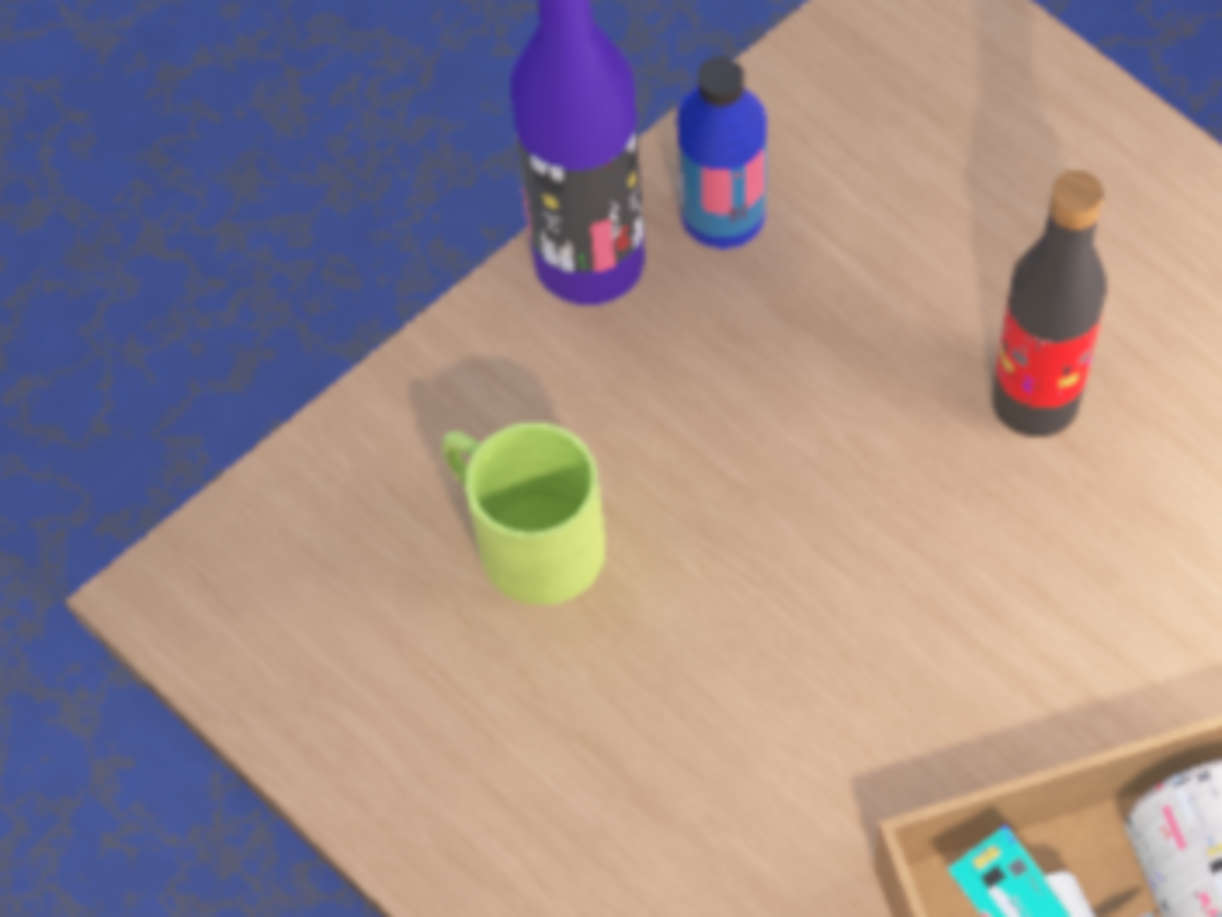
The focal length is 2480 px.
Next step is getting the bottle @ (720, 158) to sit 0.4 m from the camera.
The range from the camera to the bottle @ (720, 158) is 1.6 m.
